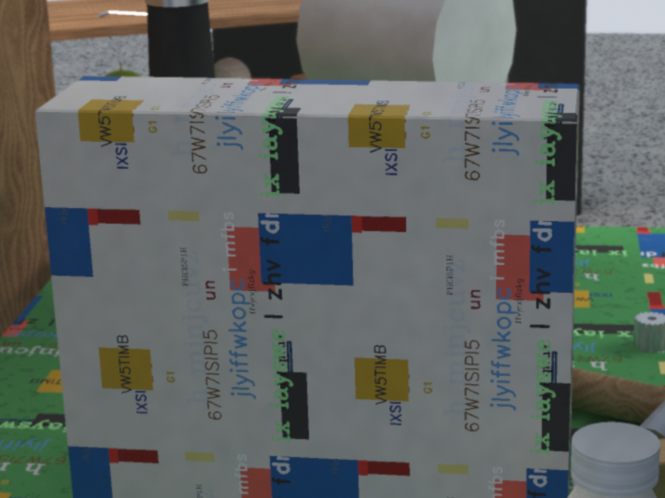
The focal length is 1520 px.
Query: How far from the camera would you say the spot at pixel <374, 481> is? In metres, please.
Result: 0.578 m
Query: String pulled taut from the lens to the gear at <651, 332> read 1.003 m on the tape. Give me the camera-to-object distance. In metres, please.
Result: 1.003 m
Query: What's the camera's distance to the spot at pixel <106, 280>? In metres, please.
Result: 0.568 m
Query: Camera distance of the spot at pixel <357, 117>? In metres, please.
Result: 0.53 m
